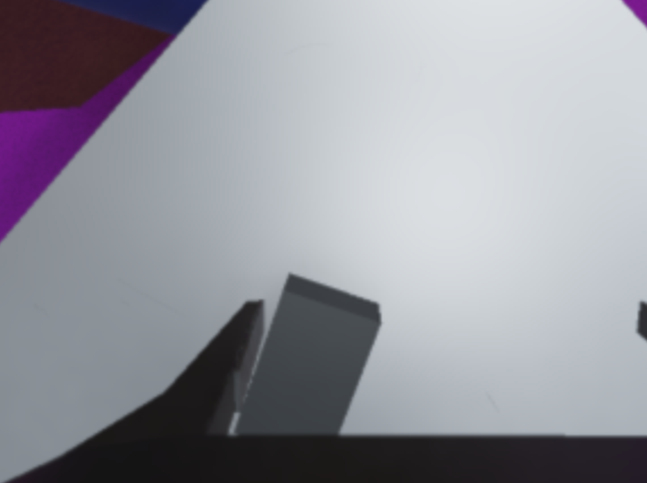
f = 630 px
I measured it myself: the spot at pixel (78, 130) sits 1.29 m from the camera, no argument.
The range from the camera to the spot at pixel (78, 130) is 1.29 m.
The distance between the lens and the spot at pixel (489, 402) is 0.35 m.
